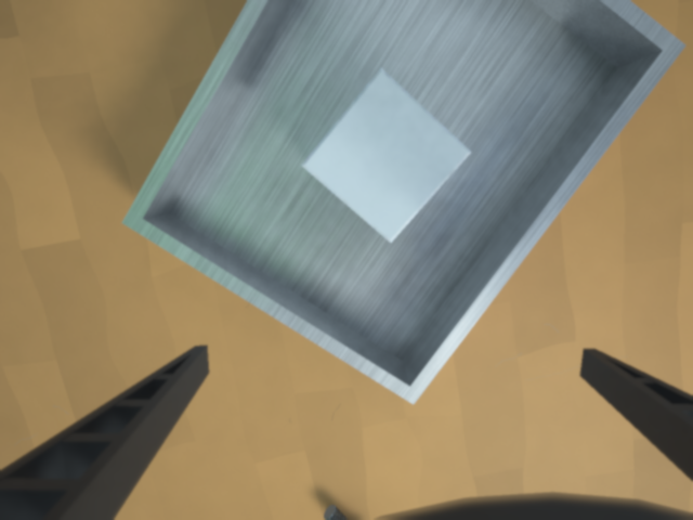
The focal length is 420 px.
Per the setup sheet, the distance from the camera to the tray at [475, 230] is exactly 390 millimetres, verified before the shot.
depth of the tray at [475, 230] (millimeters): 390
